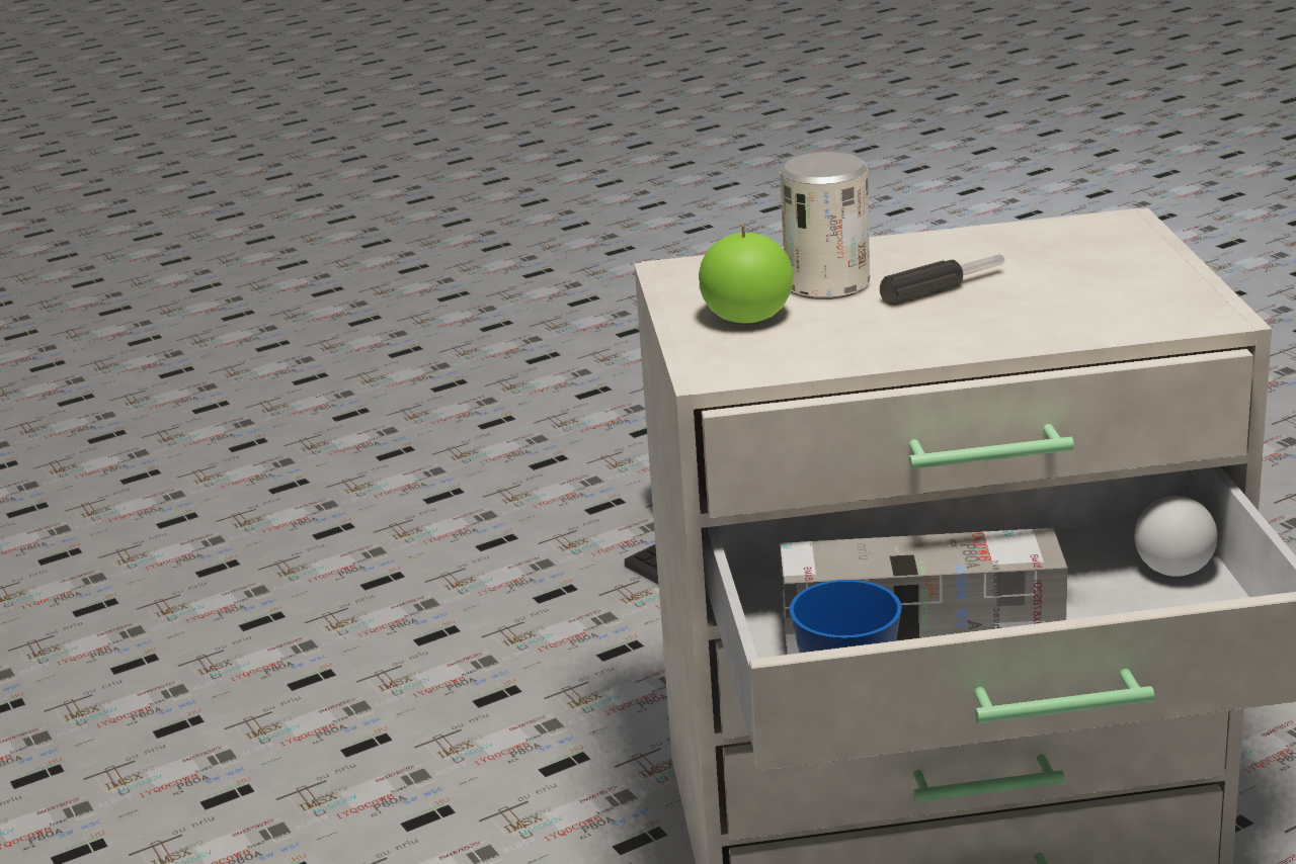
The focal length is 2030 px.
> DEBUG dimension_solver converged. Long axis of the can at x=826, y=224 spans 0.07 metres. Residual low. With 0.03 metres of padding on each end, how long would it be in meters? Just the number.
0.13
